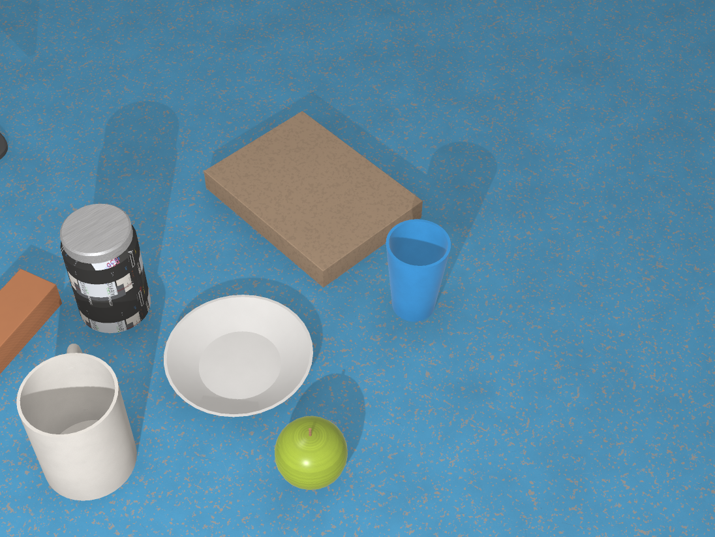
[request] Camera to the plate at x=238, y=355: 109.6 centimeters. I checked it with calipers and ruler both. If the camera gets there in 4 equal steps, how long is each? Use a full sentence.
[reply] That comes to 27.4 centimeters.
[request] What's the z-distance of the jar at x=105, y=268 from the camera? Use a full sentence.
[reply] Seen from the camera, the jar at x=105, y=268 lies at a depth of 103.4 centimeters.
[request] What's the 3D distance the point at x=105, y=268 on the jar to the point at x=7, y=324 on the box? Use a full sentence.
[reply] Measured in 3D, the distance from the point at x=105, y=268 on the jar to the point at x=7, y=324 on the box is 13.1 centimeters.
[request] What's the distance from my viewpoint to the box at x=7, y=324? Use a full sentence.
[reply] The depth of the box at x=7, y=324 is 108.2 centimeters.
